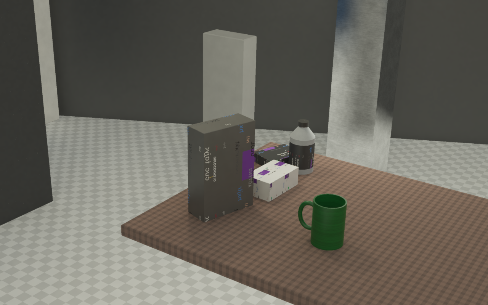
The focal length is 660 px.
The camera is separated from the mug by 143 centimetres.
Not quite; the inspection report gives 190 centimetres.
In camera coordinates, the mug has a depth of 190 centimetres.
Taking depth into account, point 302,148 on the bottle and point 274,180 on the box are 23 centimetres apart.
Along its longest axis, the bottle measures 20 centimetres.
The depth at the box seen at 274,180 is 221 centimetres.
